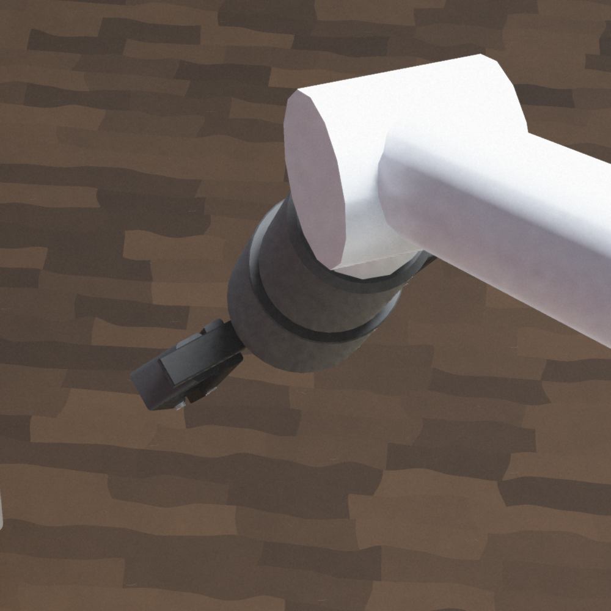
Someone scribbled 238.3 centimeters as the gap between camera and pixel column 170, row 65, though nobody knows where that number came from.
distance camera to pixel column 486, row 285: 248.3 centimeters
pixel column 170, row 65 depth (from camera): 275.7 centimeters
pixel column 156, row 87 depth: 272.5 centimeters
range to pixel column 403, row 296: 246.4 centimeters
